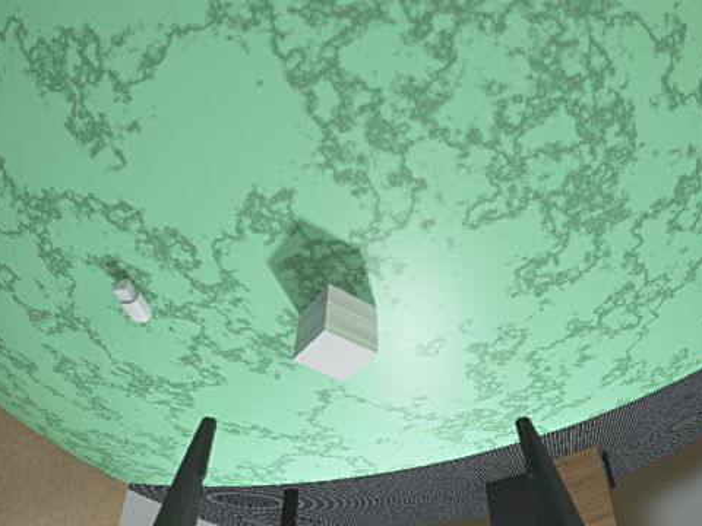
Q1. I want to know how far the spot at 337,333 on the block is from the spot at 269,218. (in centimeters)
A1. 9.1 centimetres

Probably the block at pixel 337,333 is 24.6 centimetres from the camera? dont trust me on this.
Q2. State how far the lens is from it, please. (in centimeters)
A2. 26 centimetres

